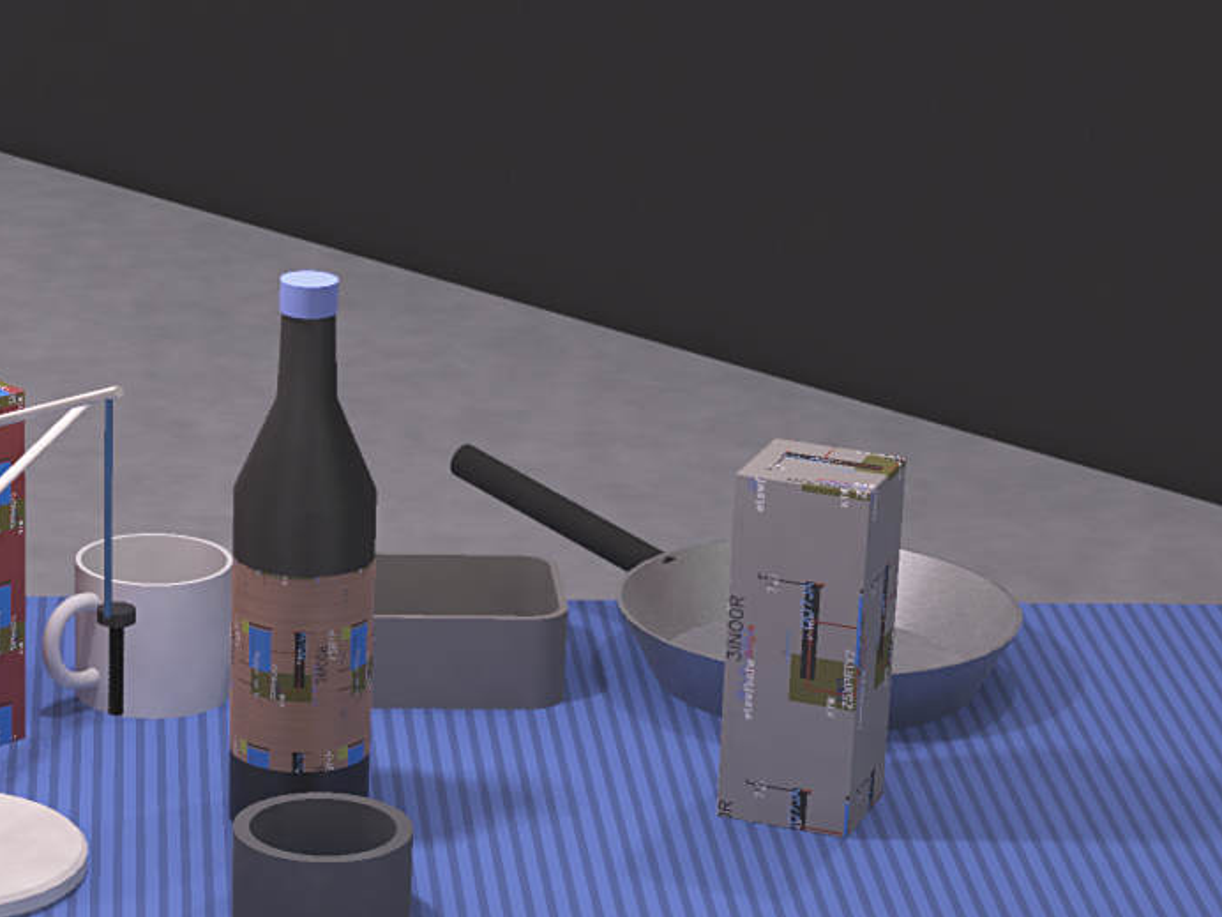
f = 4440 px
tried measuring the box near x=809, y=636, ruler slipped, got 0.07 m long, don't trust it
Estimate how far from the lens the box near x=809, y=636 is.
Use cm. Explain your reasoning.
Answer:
Actual size ≈ 20.9 cm
Edge pixels: (795, 829), (822, 445)
Size in the image = √((822 - 795)² + (829 - 445)²) = 385 px
Depth = focal length · actual size / size in the image = 4440 · 20.9 / 385 = 241.0 cm
